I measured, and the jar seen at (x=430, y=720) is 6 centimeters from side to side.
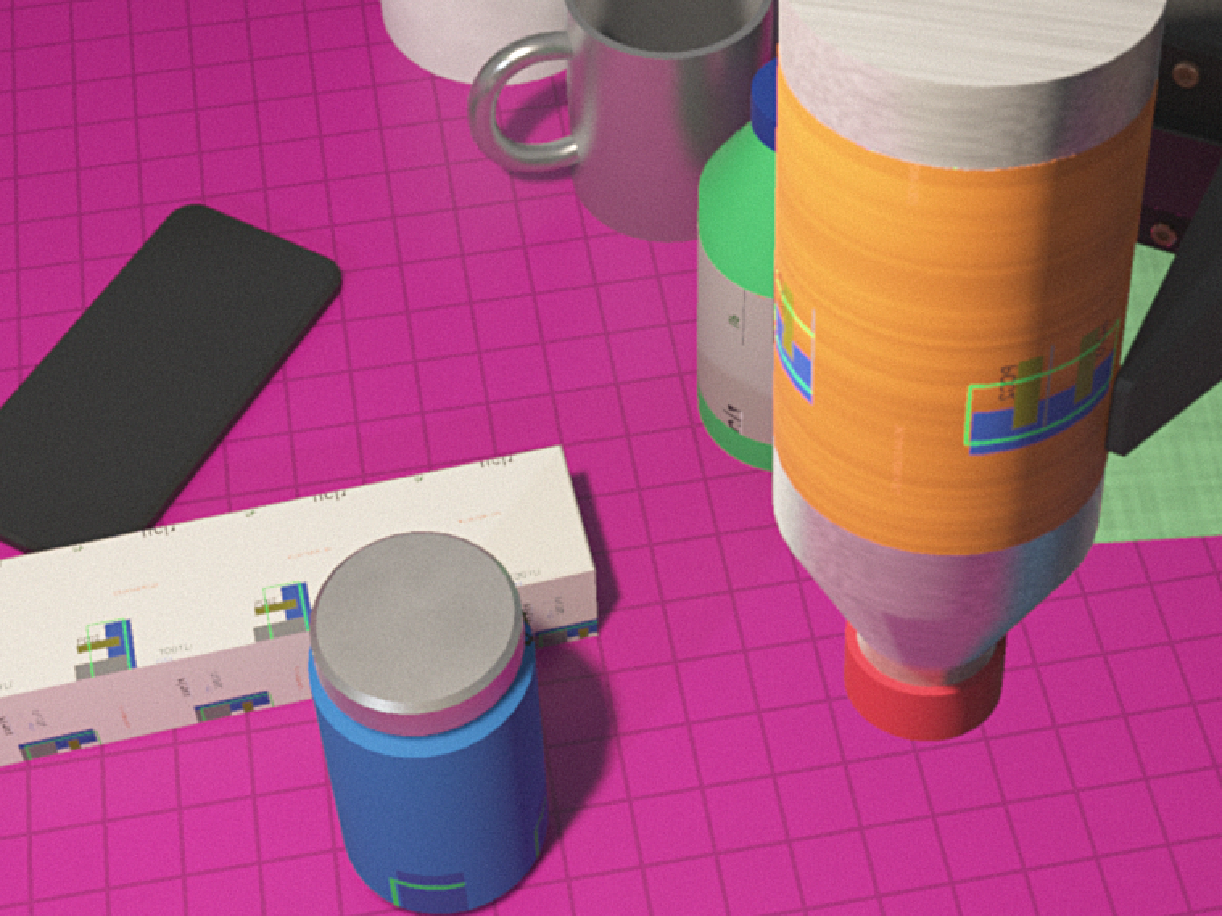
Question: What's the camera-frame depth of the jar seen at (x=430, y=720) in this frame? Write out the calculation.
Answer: True size ~ 6.0 cm (given)
Edges: (320, 736), (538, 708)
Size in pixels = sqrt((538 - 320)**2 + (736 - 708)**2) = 220 px
Focal length ~ 2570 px
Depth = focal length * true size / size in pixels = 2570 * 6.0 / 220 = 70.1 cm
